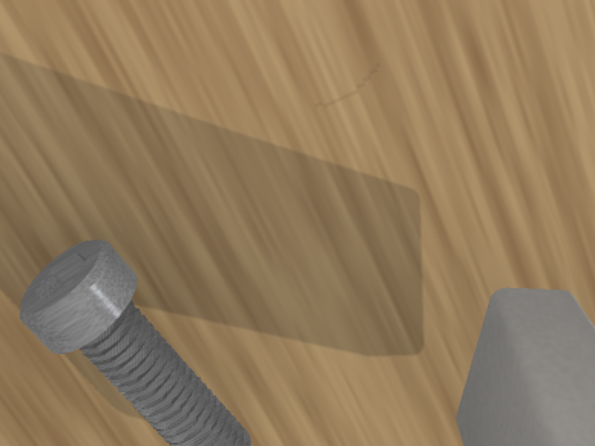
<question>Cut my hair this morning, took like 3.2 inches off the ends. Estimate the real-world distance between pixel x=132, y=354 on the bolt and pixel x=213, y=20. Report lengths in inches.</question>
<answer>About 1.4 inches.</answer>
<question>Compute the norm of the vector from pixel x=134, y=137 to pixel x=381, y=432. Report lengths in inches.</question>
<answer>approx 2.1 inches</answer>
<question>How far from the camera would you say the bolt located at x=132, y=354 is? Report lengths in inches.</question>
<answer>The camera is 3.6 inches from the bolt located at x=132, y=354.</answer>
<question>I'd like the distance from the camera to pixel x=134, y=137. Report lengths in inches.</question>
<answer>It's 3.6 inches away.</answer>
